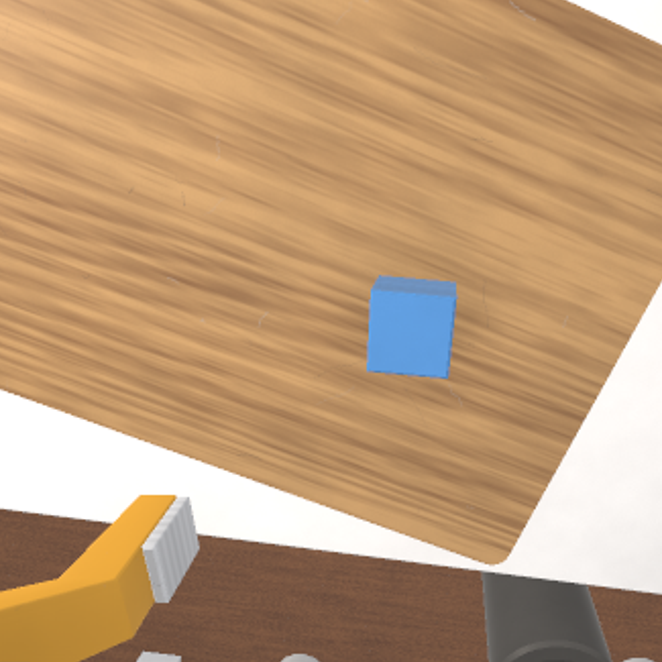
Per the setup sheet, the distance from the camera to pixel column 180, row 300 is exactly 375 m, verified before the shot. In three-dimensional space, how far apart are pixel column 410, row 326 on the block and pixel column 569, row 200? 109 mm.
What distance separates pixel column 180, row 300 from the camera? Roughly 375 mm. The 375 m figure must have the wrong number or unit.
